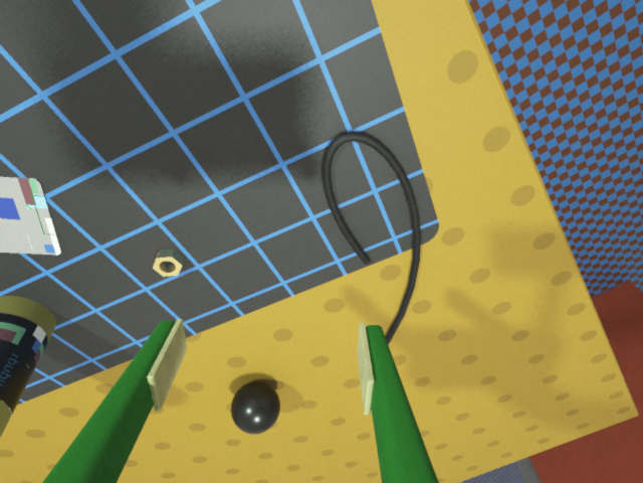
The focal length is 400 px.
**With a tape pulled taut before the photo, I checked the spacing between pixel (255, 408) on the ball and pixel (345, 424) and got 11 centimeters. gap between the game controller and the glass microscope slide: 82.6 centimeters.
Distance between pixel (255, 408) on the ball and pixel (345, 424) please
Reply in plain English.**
It comes to 11 centimeters.

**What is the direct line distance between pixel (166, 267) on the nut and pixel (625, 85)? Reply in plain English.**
It comes to 112.2 centimeters.

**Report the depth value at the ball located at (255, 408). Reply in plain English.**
25.2 centimeters from the camera.

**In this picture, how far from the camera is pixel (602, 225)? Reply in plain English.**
The depth is 119.5 centimeters.

